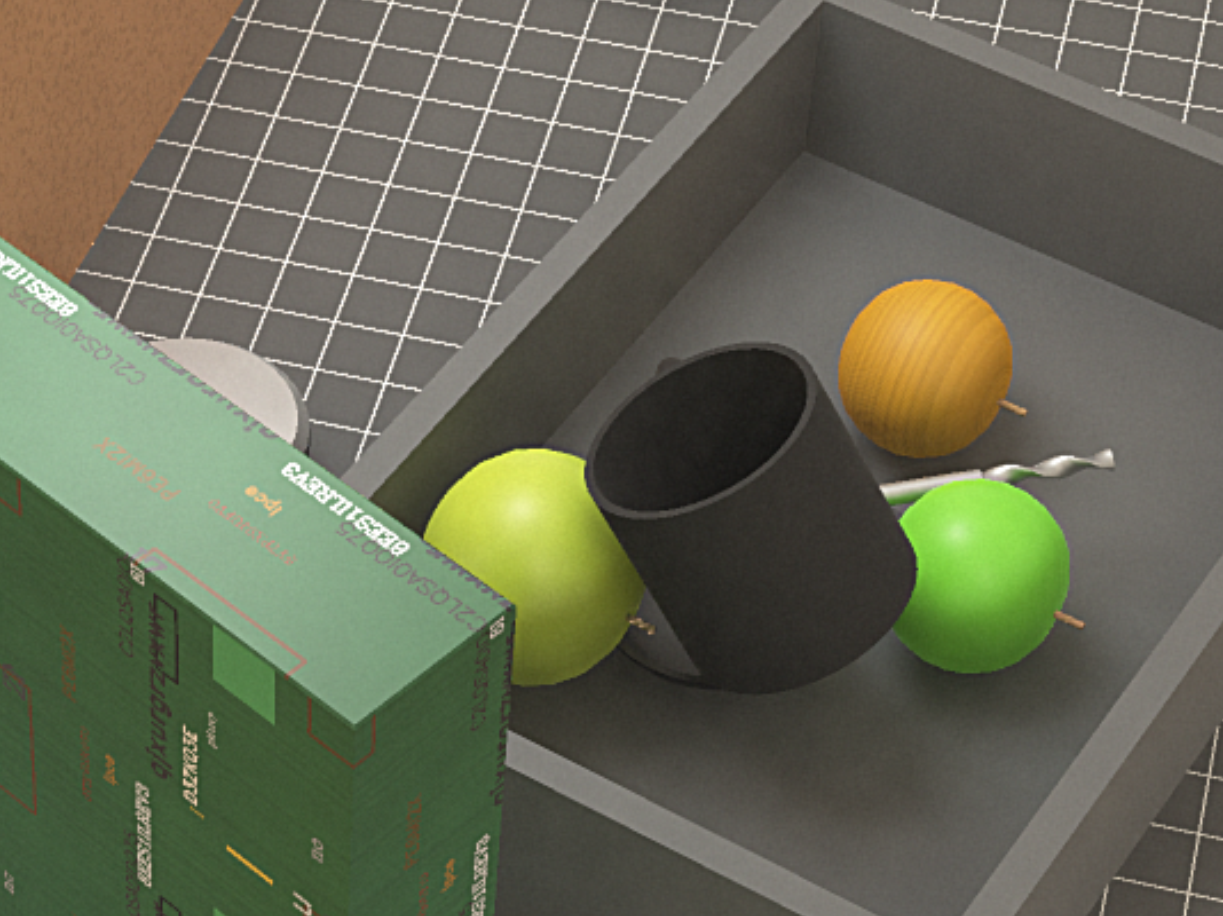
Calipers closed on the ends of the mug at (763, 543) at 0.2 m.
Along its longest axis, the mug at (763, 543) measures 0.2 m.
